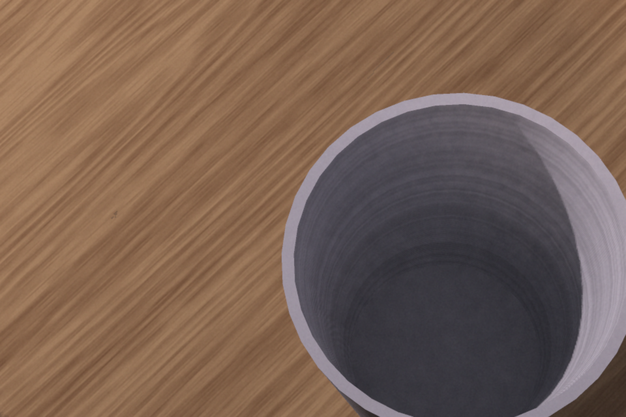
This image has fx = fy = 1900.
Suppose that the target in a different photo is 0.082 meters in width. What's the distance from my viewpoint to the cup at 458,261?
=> Around 0.563 meters.
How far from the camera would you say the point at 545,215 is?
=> Around 0.509 meters.
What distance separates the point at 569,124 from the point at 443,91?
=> Around 0.04 meters.
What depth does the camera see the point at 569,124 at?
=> Around 0.583 meters.
